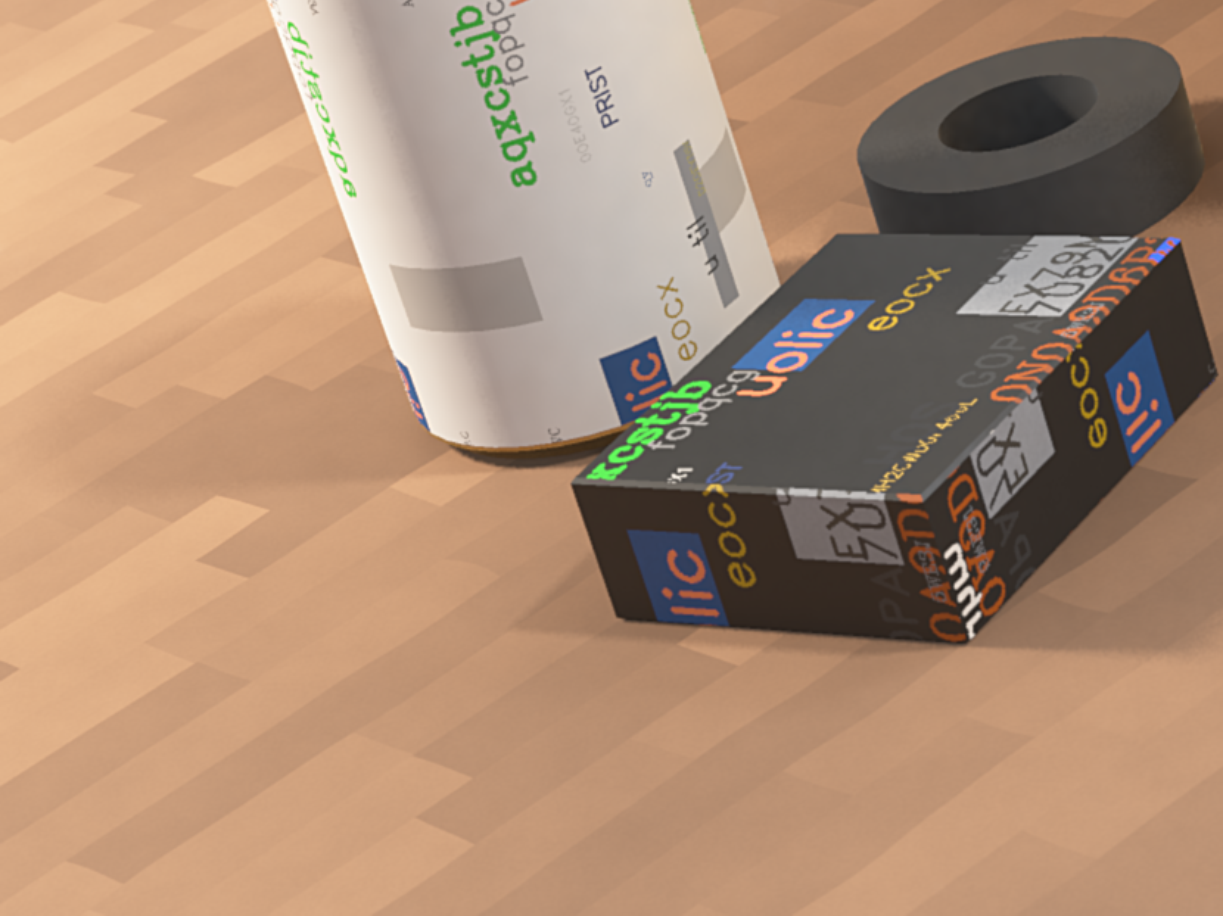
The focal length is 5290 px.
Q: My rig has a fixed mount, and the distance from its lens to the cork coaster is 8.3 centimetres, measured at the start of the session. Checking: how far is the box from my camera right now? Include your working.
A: Physical size ≈ 10.1 cm
Edges: (702, 623), (1117, 237)
Size in the image = √((1117 - 702)² + (623 - 237)²) = 567 px
Depth = focal length × physical size / size in the image = 5290 × 10.1 / 567 = 94.2 cm
